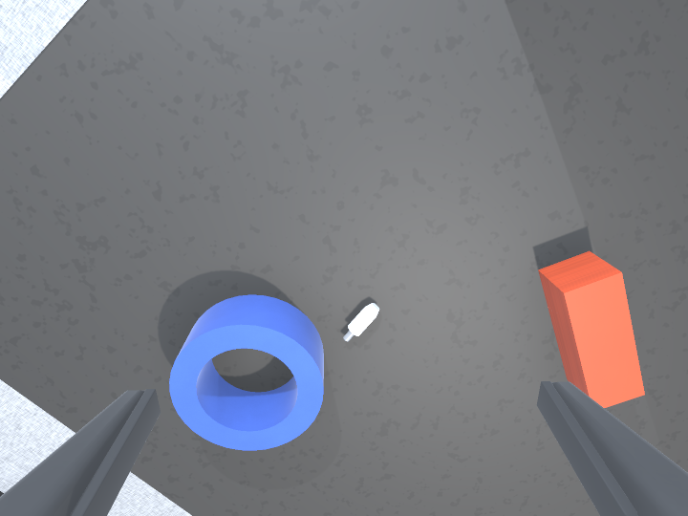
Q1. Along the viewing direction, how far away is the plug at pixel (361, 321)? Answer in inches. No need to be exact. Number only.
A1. 14

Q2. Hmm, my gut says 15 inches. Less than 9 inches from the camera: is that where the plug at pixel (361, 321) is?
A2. No.

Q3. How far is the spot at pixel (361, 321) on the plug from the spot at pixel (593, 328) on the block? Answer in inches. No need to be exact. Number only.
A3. 7

